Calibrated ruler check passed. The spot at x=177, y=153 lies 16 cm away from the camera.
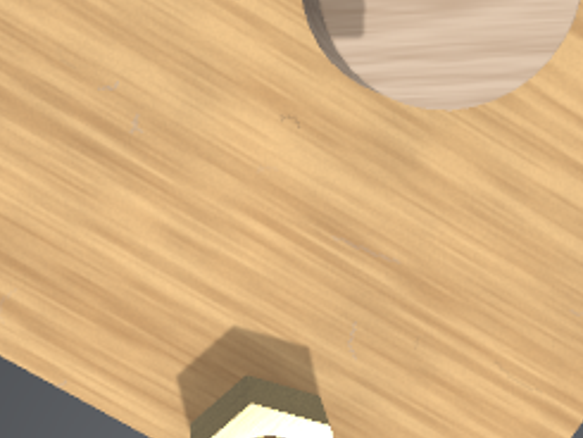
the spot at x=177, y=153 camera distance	16 cm
